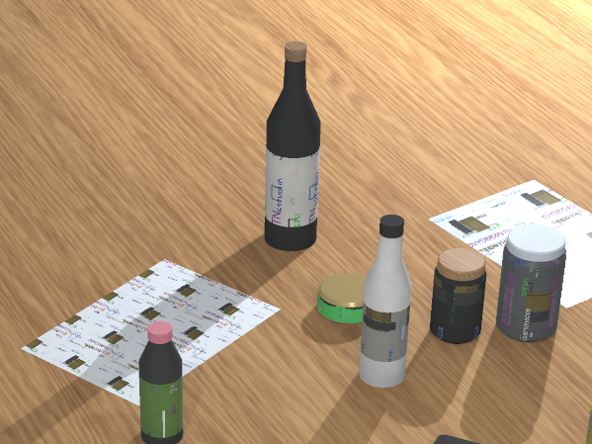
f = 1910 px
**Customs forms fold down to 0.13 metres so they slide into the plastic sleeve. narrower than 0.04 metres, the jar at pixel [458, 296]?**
no

